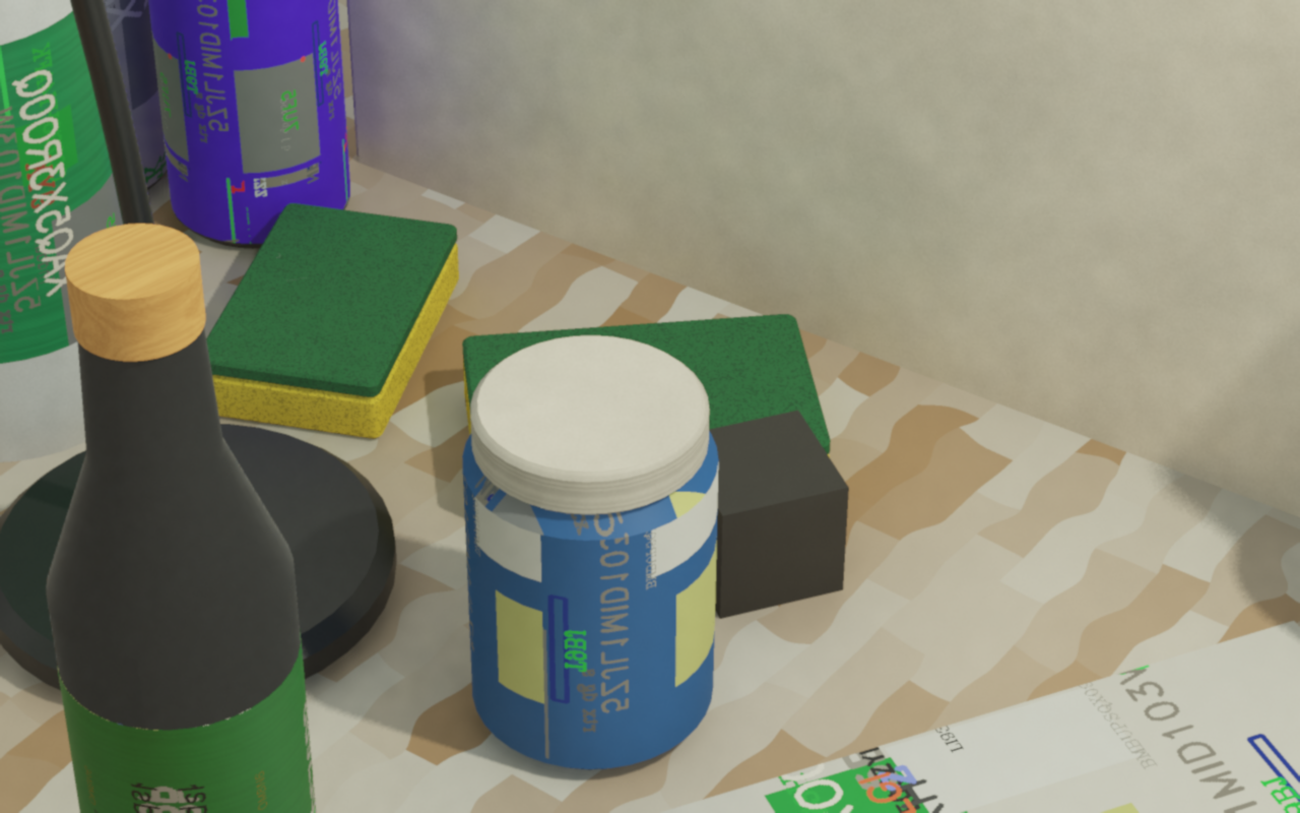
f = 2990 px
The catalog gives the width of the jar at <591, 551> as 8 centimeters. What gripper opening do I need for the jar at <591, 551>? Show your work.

True size = 8.0 cm (your figure)
There's nothing to calculate: the width is 8.0 cm.
